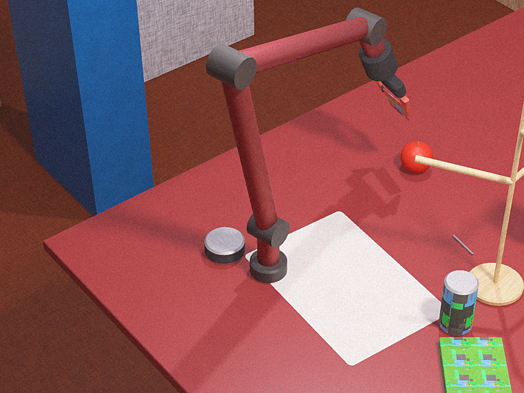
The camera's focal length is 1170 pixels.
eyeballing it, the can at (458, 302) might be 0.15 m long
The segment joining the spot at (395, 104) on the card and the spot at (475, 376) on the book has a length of 0.67 m.
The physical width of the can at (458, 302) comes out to 0.06 m.
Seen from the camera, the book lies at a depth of 2.19 m.
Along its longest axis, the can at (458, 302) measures 0.13 m.
